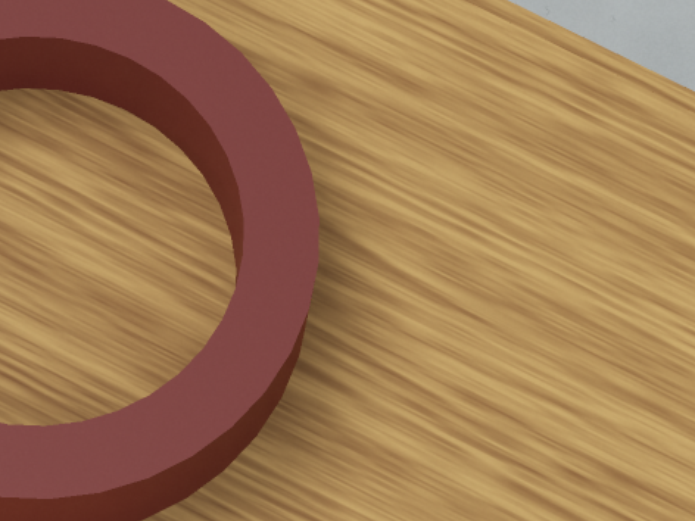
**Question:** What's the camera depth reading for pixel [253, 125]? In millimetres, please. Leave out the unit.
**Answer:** 885

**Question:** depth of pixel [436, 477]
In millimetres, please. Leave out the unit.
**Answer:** 889

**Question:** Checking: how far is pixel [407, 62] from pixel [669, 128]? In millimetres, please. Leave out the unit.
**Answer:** 51

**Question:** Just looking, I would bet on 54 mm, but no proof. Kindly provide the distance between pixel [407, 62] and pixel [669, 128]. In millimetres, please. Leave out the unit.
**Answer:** 51

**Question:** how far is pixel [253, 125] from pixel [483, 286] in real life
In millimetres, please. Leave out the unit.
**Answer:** 55

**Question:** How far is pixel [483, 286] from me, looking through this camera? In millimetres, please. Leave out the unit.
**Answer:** 903

